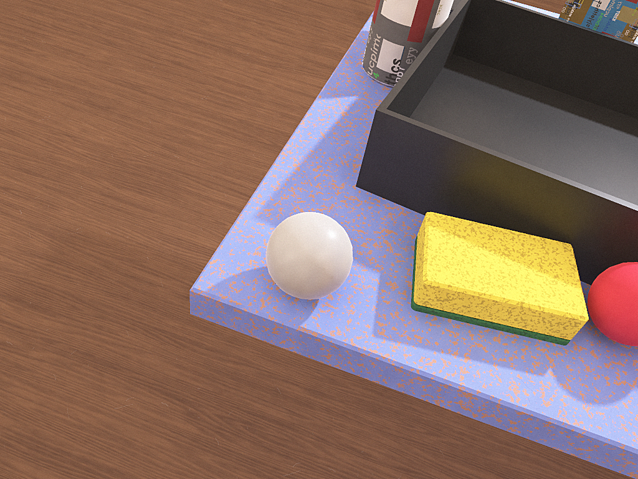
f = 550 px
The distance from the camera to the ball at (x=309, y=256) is 32.8cm.
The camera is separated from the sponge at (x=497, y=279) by 36.3cm.
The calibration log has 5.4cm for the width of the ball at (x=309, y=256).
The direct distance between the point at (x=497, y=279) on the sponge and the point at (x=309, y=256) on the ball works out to 13.1cm.
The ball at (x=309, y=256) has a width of 5.4cm.
